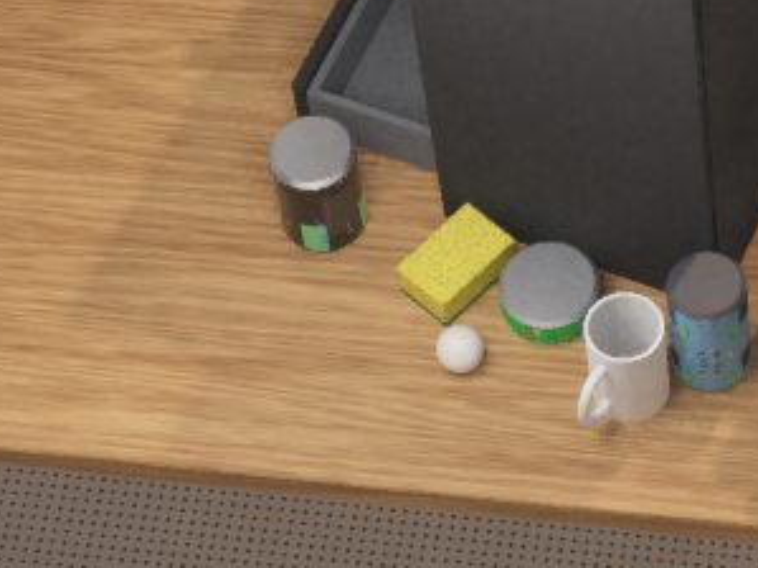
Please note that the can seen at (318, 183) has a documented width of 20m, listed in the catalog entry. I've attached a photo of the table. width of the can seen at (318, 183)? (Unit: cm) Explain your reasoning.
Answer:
20m can't be right, so I'll go by the picture.
Distance ≈ 381.6 cm
Edge pixels: (277, 192), (362, 175)
Apparent span = √((362 - 277)² + (192 - 175)²) = 87 px
Focal length ≈ 4550 px
Physical span = distance · apparent span / focal length = 381.6 · 87 / 4550 = 7.3 cm
